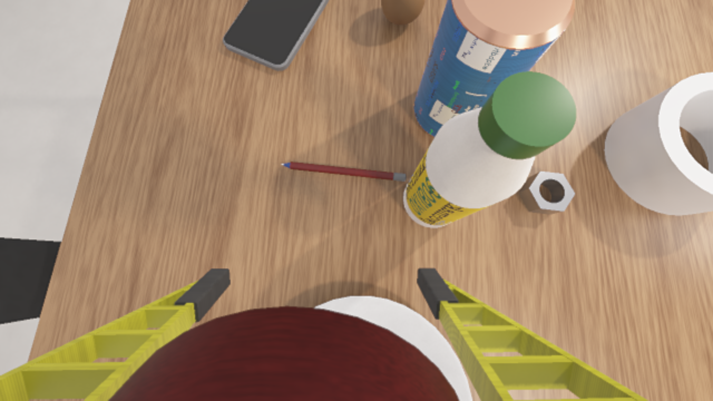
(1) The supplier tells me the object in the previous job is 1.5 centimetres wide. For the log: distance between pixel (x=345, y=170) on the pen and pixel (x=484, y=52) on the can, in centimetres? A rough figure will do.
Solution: ~14 centimetres.
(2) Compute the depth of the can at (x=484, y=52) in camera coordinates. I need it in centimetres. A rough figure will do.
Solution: ~15 centimetres.
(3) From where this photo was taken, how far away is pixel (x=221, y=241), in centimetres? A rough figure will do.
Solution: ~24 centimetres.
